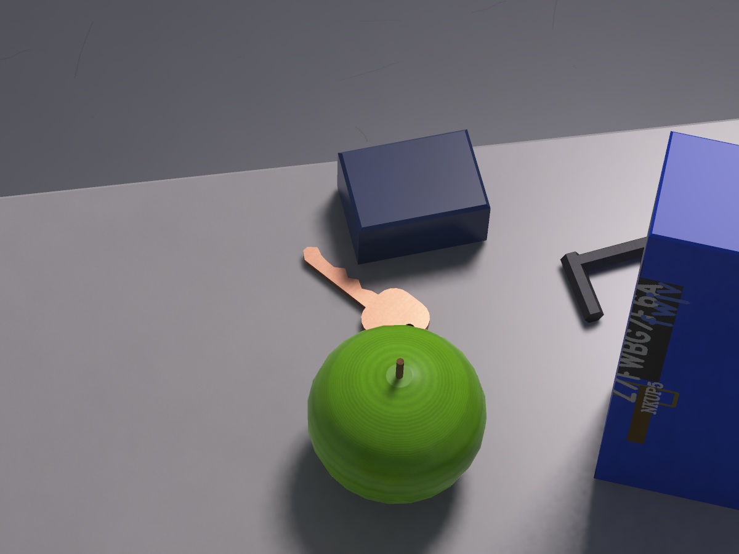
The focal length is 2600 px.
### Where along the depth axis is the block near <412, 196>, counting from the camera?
About 36.7 inches

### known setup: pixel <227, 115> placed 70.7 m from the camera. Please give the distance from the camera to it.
That 70.7 m doesn't fit this picture. I'd estimate 70.7 inches.

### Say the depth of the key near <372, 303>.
About 36.8 inches

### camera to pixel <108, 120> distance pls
About 70.5 inches

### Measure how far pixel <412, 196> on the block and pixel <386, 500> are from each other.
About 4.7 inches

